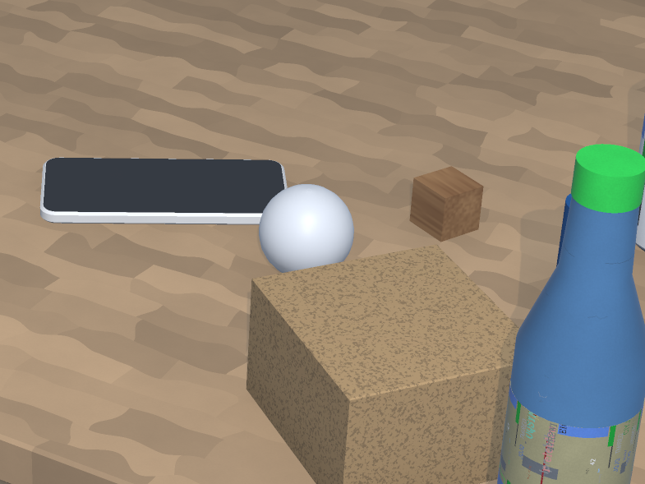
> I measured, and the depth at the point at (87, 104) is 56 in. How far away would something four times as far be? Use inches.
224
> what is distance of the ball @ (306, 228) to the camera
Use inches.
46.9
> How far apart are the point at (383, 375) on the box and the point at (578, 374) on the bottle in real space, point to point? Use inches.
5.8
